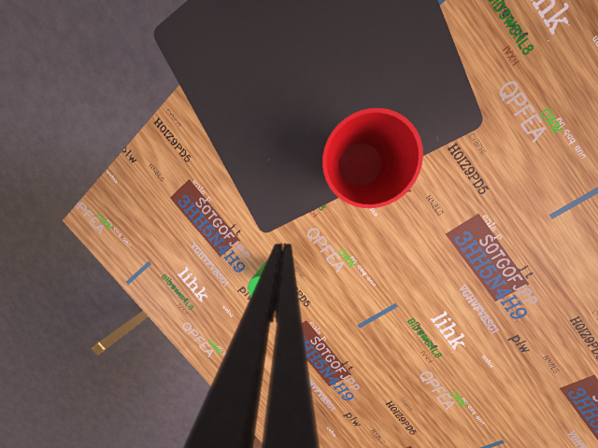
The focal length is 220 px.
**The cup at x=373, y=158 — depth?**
24.4 cm

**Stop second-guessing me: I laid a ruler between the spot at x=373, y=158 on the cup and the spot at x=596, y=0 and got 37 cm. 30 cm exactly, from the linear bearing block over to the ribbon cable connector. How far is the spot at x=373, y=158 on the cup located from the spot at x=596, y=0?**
37 cm

